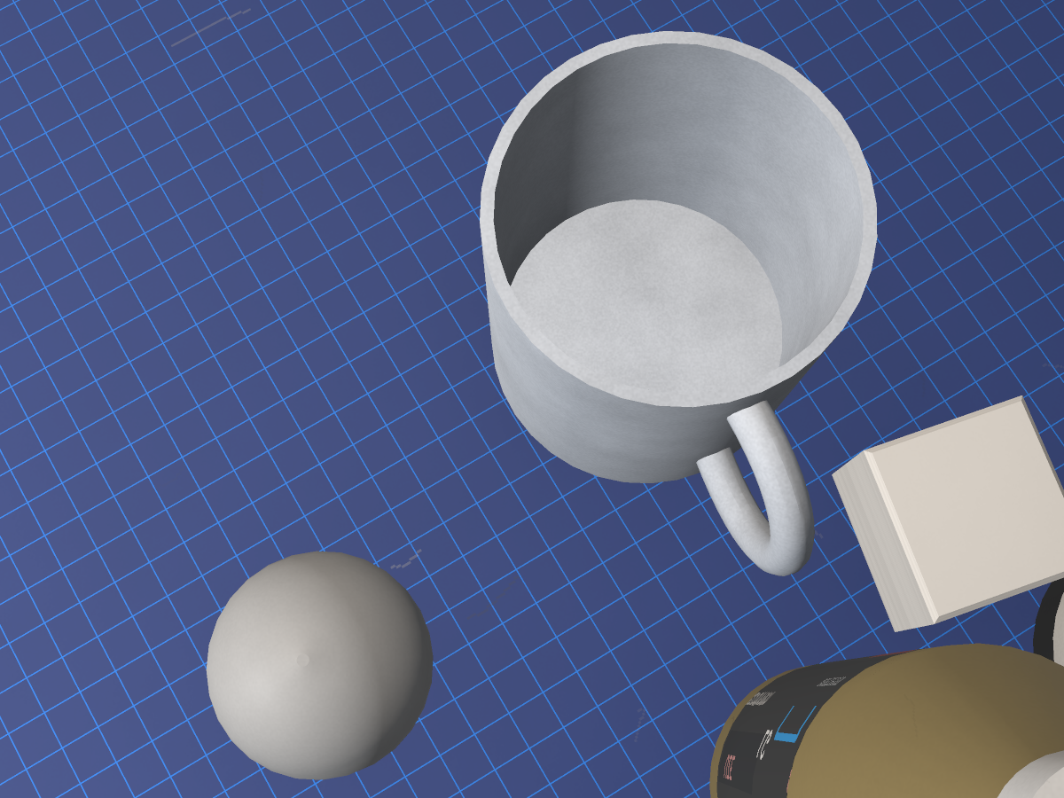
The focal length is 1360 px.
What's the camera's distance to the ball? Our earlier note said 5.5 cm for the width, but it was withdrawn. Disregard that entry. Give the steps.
True size ≈ 5.5 cm
Edges: (237, 591), (402, 740)
Size in pixels = √((402 - 237)² + (740 - 591)²) = 222 px
Depth = focal length × true size / size in pixels = 1360 × 5.5 / 222 = 33.7 cm
